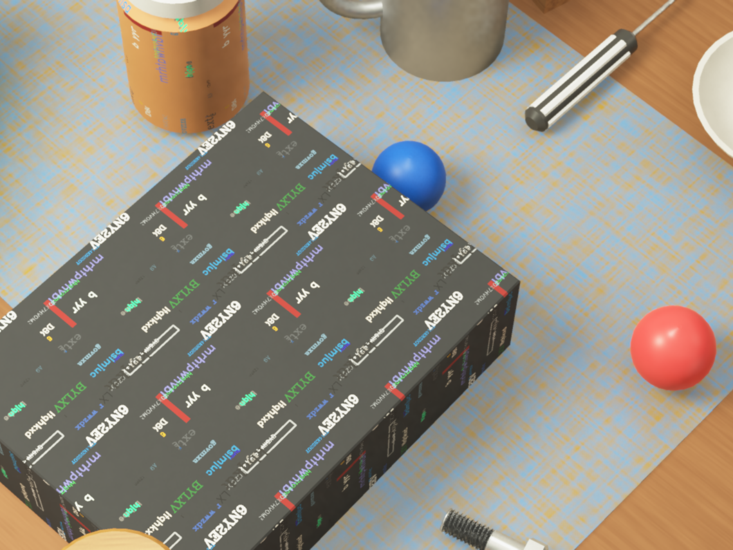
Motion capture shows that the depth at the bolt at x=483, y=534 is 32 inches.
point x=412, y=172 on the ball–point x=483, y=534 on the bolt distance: 7 inches.
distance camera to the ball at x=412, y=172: 35 inches.
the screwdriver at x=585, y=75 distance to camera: 37 inches.
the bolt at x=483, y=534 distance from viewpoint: 32 inches.
